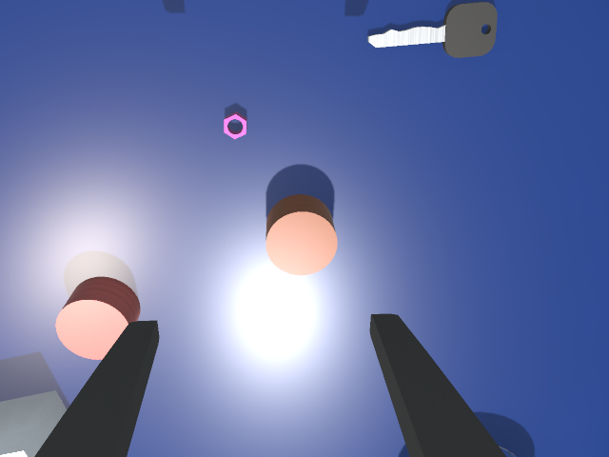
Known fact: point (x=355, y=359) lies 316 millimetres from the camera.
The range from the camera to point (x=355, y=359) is 316 millimetres.
